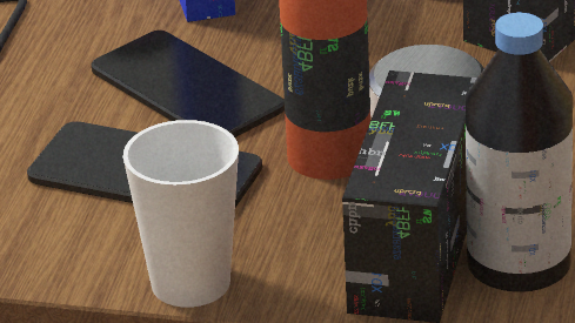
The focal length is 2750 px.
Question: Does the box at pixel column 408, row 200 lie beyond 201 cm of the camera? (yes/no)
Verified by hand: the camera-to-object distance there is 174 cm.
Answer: No.

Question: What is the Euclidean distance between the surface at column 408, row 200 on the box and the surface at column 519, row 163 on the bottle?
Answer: 8 cm.

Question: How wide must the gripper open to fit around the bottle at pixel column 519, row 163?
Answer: 7 cm.

